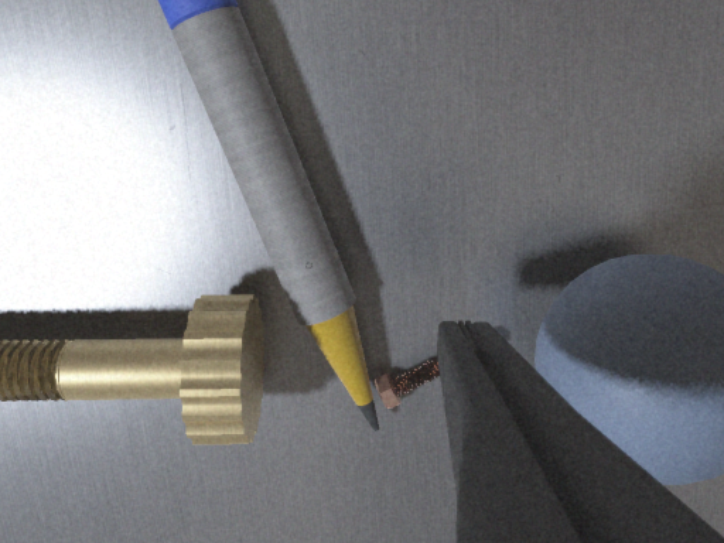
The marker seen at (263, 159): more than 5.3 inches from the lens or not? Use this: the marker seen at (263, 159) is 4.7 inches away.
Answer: no
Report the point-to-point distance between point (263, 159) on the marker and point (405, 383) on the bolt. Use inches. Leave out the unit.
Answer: 2.5
